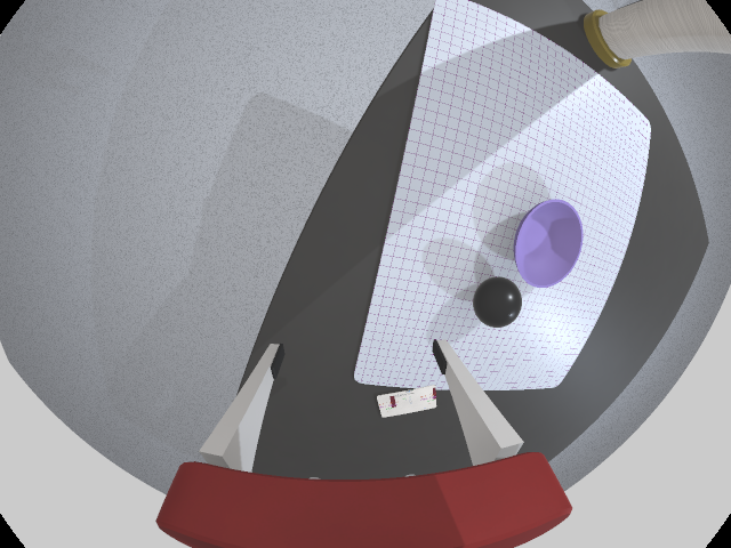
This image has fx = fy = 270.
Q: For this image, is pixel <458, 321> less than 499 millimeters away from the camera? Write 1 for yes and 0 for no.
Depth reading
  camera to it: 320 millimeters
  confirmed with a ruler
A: 1.
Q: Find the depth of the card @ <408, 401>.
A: 371 millimeters.
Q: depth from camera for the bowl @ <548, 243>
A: 280 millimeters.
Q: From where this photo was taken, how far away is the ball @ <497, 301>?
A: 254 millimeters.
